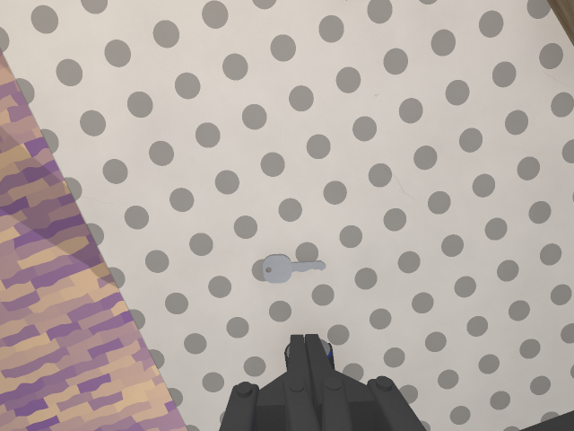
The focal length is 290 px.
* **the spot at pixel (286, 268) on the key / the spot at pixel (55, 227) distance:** 89.3 centimetres
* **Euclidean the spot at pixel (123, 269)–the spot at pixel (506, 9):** 31.1 centimetres
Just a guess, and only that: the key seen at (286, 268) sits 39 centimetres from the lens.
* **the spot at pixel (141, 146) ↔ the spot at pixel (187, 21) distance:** 8.5 centimetres
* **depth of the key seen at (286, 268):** 20.1 centimetres
